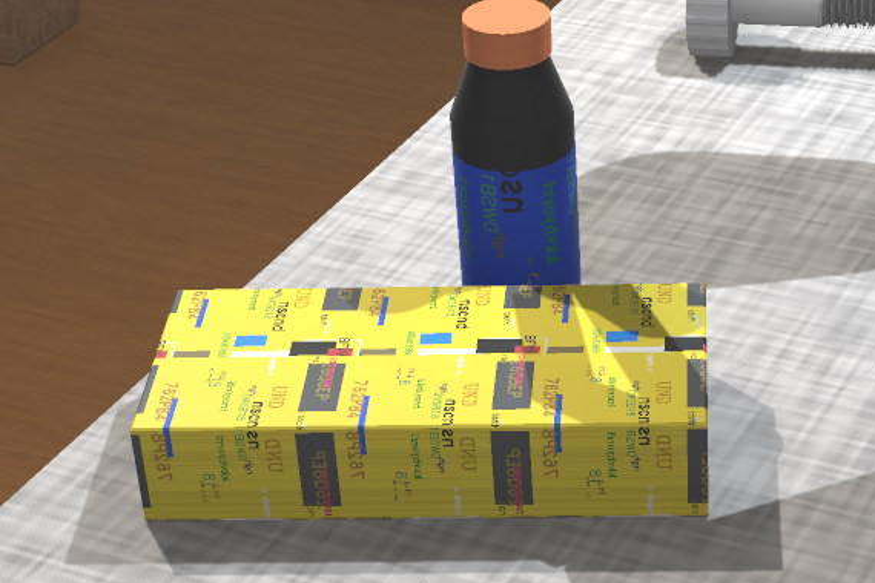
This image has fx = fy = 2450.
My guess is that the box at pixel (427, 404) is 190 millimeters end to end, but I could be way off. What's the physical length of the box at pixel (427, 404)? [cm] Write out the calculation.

Distance ≈ 78.3 cm
Endpoints: (140, 404), (706, 399)
Apparent size = √((706 - 140)² + (404 - 399)²) = 566 px
Actual size = distance × apparent size / focal length = 78.3 × 566 / 2450 = 18.1 cm
